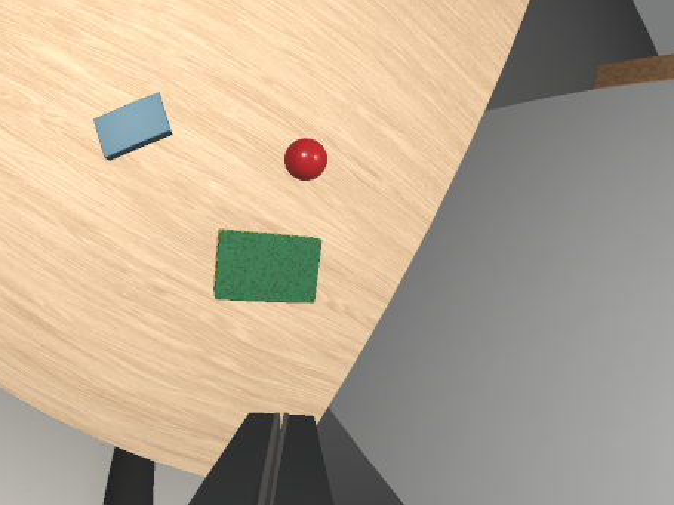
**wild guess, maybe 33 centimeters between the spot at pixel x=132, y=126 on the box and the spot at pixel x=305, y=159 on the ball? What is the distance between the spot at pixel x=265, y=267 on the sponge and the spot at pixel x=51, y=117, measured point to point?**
31 centimeters

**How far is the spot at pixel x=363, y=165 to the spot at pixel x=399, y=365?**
60 centimeters

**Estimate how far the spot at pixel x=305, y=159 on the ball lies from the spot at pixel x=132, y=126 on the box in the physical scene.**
18 centimeters

